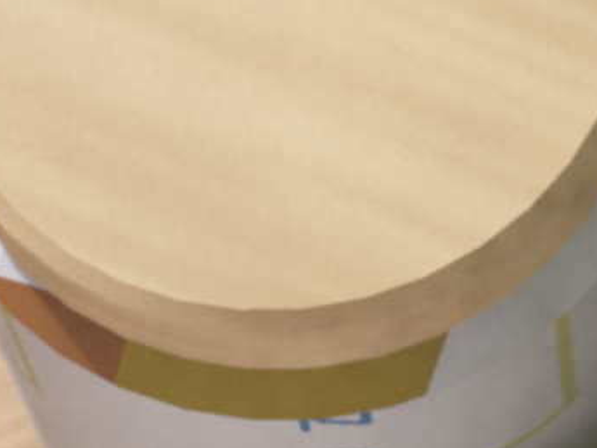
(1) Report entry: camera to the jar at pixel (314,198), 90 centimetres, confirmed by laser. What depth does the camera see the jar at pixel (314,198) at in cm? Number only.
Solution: 90
